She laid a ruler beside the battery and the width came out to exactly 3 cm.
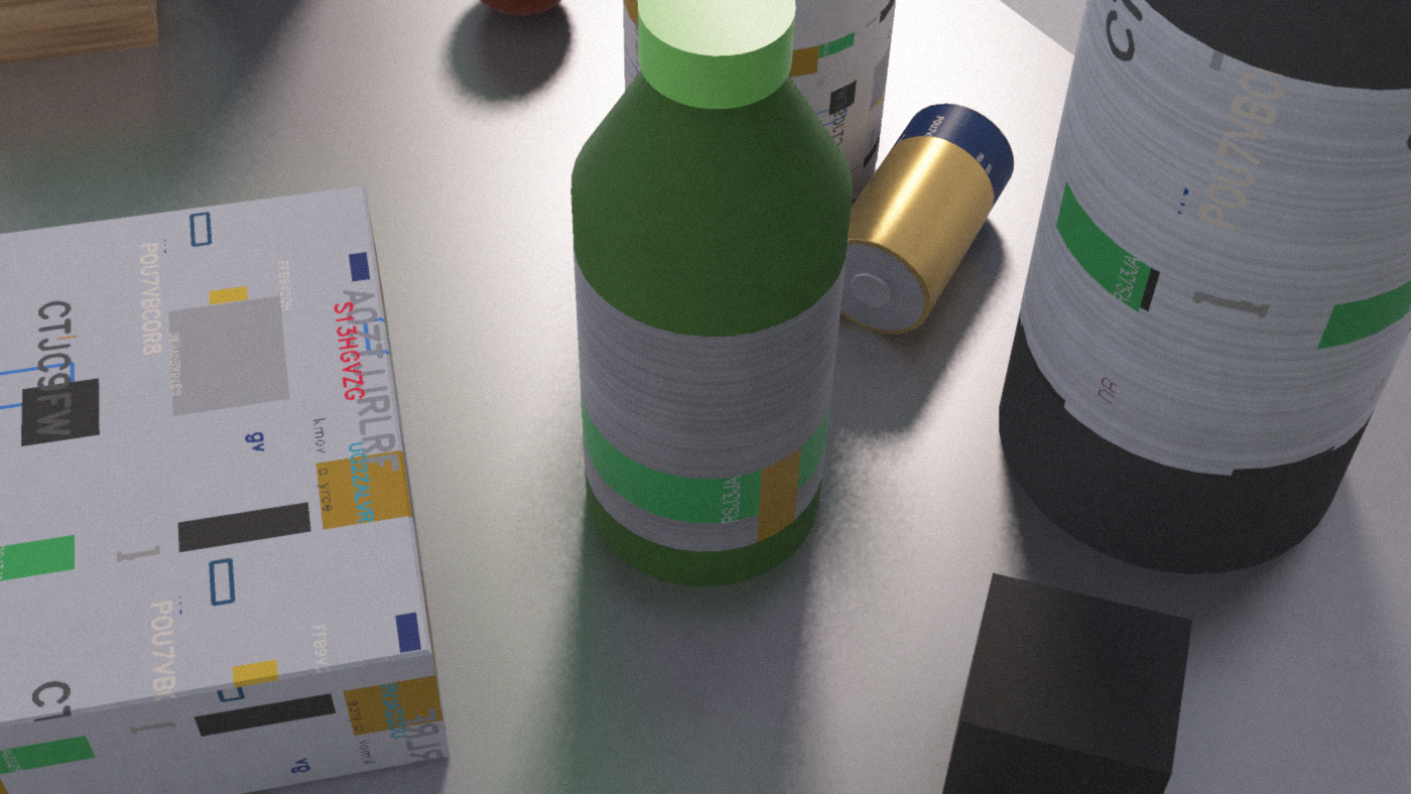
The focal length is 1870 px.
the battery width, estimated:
3 cm.
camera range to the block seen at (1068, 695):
36 cm.
